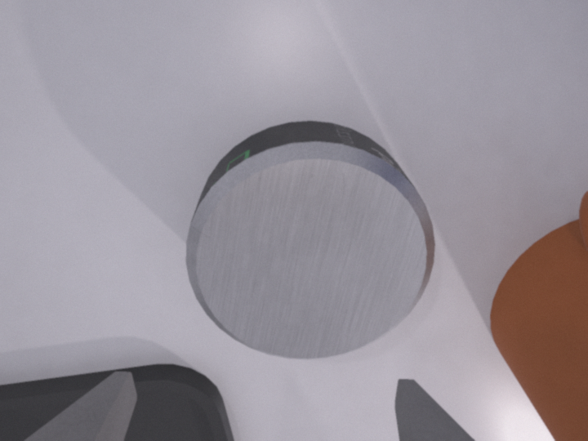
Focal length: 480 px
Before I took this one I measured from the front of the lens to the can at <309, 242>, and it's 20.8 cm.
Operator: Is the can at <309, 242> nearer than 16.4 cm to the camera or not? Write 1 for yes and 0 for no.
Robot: 0
